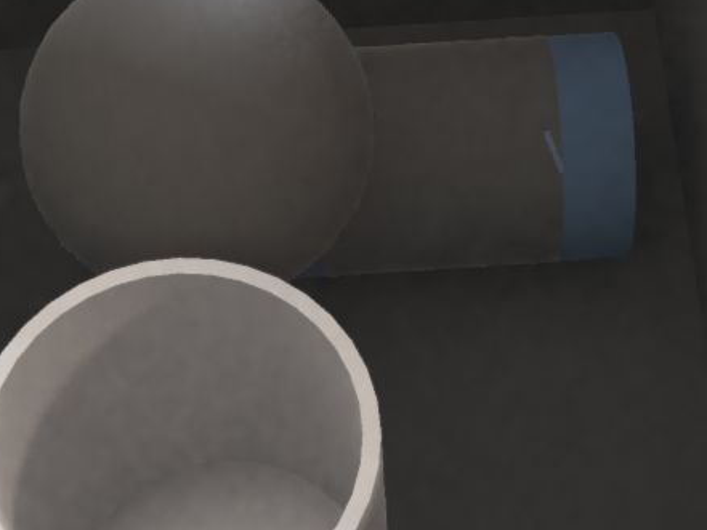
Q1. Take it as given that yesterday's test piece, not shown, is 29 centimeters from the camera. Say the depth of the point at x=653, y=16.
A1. 46.4 centimeters

